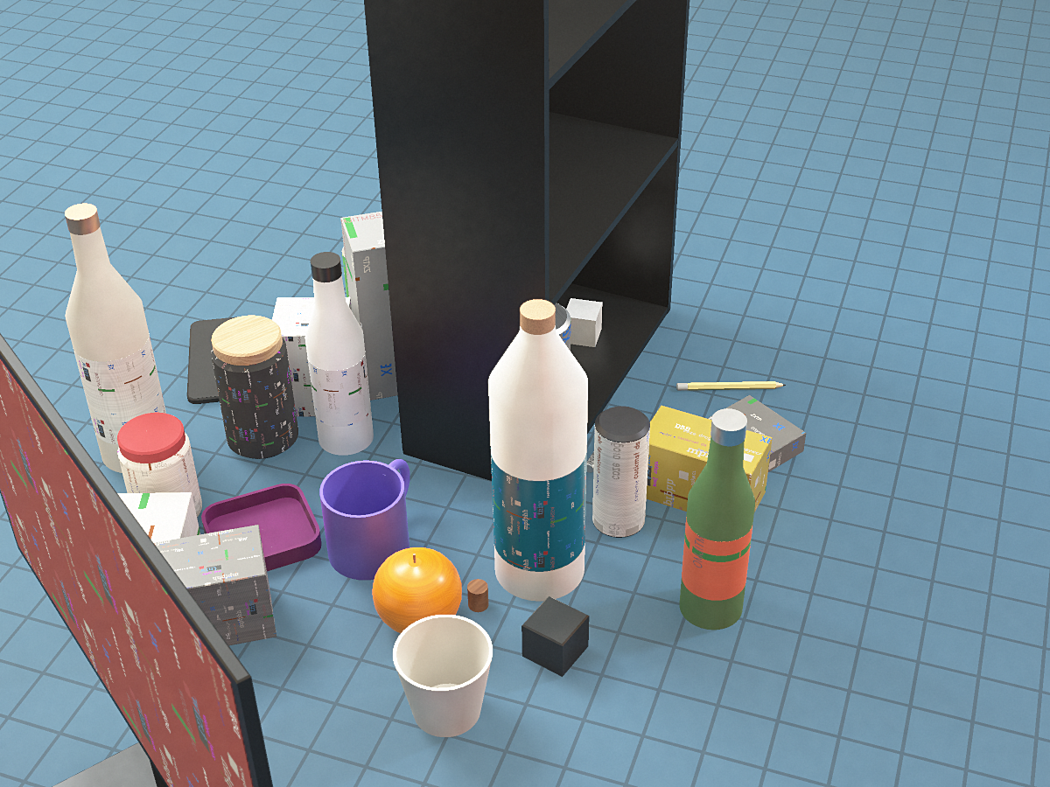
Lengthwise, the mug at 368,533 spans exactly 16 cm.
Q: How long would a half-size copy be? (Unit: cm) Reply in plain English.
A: That would be 8 cm.
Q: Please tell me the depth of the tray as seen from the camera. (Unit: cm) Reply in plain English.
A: The tray is at a depth of 203 cm.
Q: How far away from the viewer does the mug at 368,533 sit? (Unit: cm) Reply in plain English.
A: Relative to the camera, the mug at 368,533 sits at a depth of 189 cm.
